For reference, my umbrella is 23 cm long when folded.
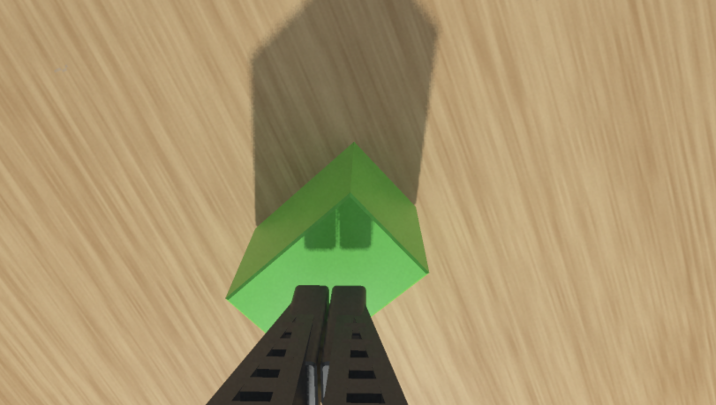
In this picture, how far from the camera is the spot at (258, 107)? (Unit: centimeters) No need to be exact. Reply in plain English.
That's 17 cm.
